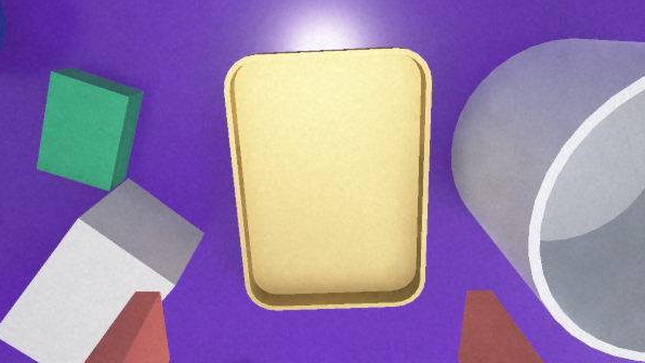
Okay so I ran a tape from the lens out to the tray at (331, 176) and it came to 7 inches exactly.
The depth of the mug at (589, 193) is 7 inches.
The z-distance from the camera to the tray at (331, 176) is 7 inches.
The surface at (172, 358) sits 8 inches from the camera.
